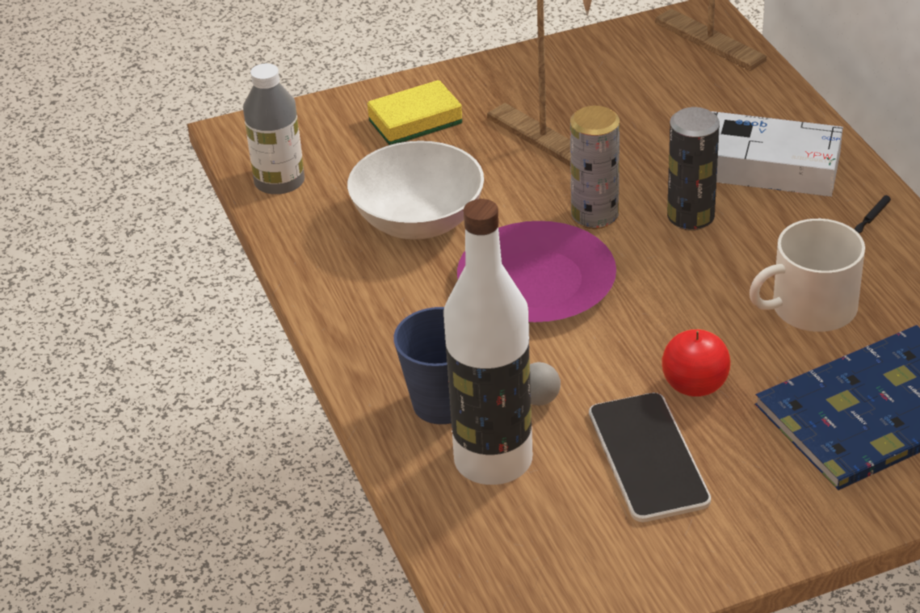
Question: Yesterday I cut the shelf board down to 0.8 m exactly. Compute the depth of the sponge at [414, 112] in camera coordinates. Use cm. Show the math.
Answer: True size ≈ 10.4 cm
Edge pixels: (373, 125), (456, 99)
Size in pixels = √((456 - 373)² + (125 - 99)²) = 87 px
Focal length ≈ 1880 px
Depth = focal length × true size / size in pixels = 1880 × 10.4 / 87 = 224.7 cm
